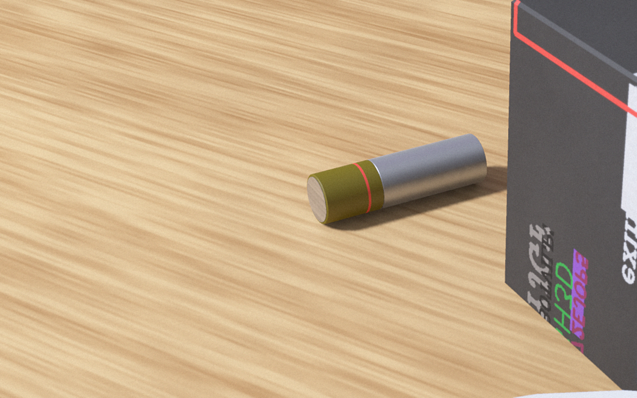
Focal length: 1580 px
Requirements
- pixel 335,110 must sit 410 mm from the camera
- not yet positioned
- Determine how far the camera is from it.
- Looks like 496 mm.
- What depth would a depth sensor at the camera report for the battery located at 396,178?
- It's 435 mm away.
